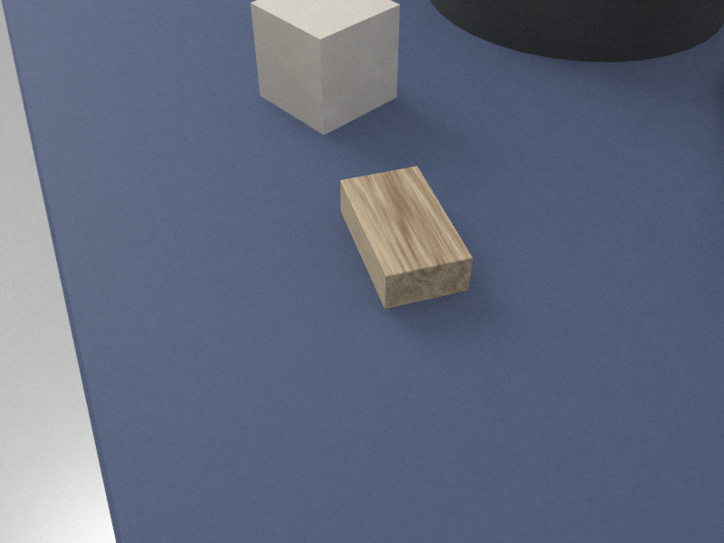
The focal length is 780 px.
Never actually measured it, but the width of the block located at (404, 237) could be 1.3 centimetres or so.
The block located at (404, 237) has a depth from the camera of 30.6 centimetres.
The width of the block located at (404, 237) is 3.8 centimetres.
